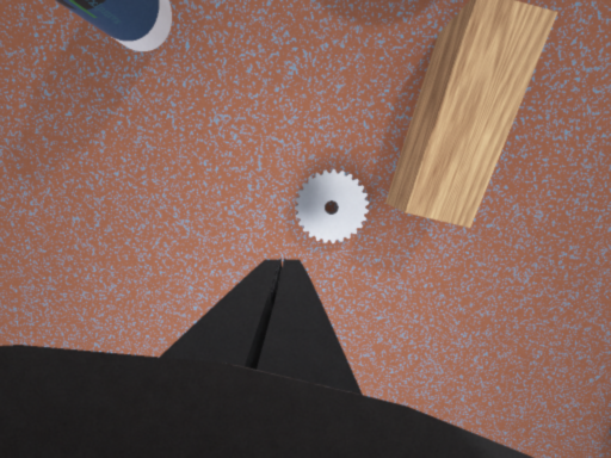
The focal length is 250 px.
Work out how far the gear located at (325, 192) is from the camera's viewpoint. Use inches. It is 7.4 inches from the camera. I'll go with the given 7.4 inches.
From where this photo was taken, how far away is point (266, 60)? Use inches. 7 inches from the camera.
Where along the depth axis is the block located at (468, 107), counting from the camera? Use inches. The camera is 5.6 inches from the block located at (468, 107).
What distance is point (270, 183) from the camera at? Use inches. That's 7.8 inches.
